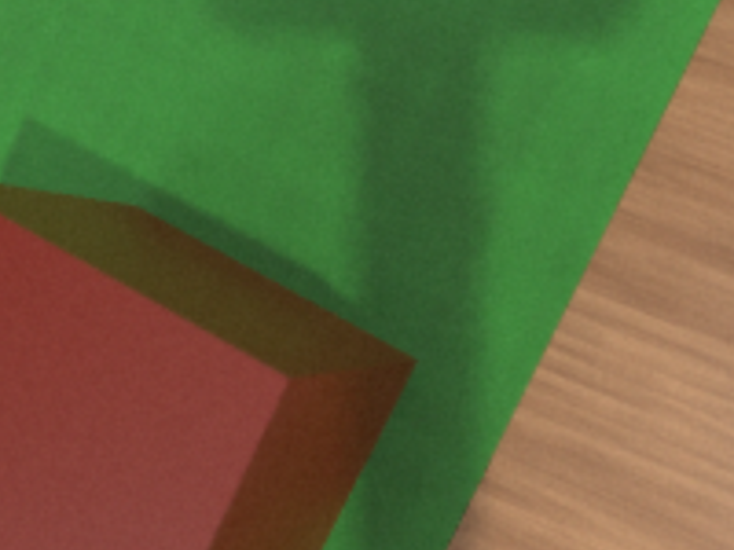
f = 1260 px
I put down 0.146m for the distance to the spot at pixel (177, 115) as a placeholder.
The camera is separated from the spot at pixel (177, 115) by 0.202m.
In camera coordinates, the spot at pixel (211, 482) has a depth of 0.141m.
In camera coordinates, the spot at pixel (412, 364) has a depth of 0.188m.
